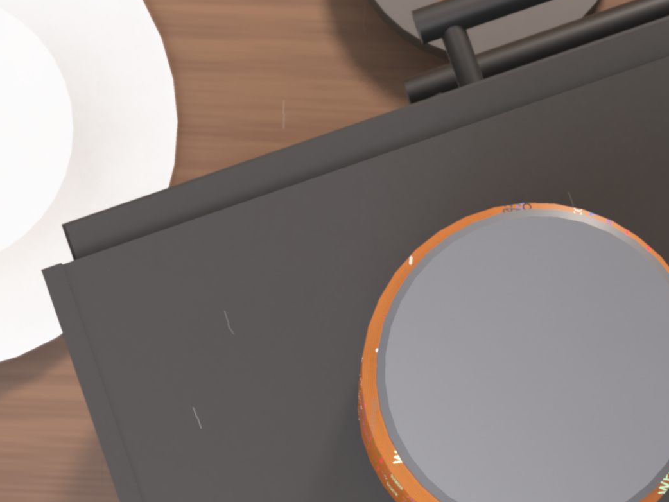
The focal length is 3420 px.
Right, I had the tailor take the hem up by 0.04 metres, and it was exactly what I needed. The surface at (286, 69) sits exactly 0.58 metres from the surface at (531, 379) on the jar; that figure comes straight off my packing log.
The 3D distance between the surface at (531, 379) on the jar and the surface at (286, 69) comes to 0.58 metres.
